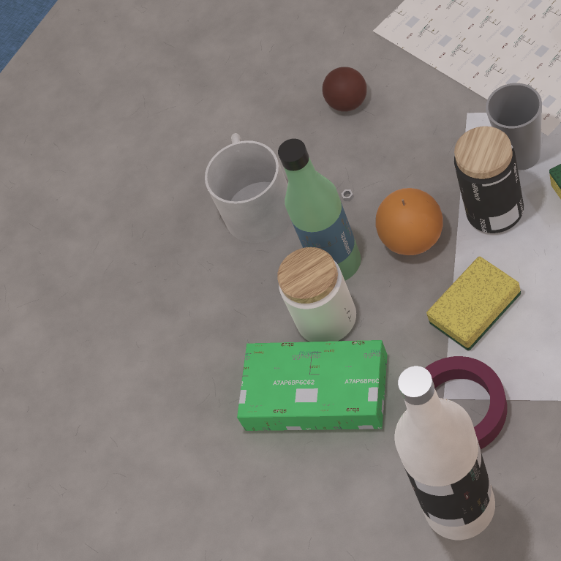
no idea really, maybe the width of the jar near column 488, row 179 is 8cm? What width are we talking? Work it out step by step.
Distance from the camera ≈ 156.3 cm
Edge pixels: (460, 184), (518, 174)
Size in the image = √((518 - 460)² + (184 - 174)²) = 59 px
Focal length ≈ 1390 px
True size = distance from the camera · size in the image / focal length = 156.3 · 59 / 1390 = 6.6 cm
